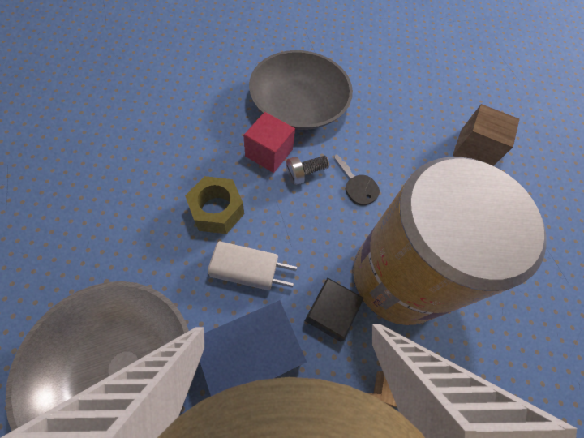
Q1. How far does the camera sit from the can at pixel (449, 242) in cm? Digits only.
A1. 16.2

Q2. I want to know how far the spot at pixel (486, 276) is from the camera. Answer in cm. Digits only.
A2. 15.6

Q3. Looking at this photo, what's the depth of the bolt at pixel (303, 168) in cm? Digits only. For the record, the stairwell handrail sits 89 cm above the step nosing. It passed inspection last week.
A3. 28.7

